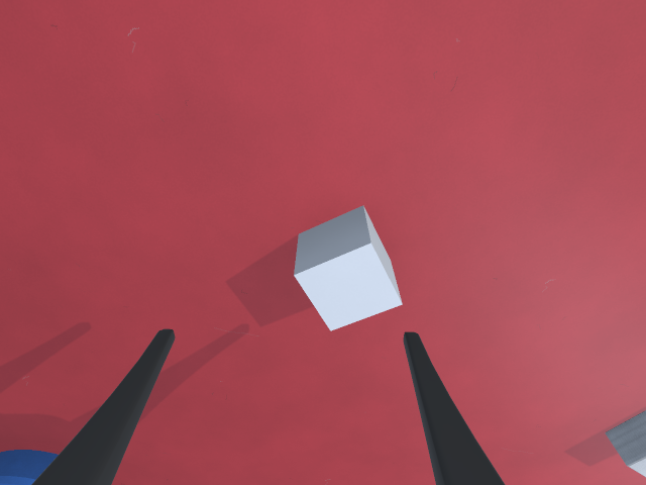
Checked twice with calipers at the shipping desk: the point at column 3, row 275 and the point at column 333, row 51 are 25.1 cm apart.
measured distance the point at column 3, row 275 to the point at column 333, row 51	25.1 cm
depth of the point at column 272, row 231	23.5 cm
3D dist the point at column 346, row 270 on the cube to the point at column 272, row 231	6.1 cm
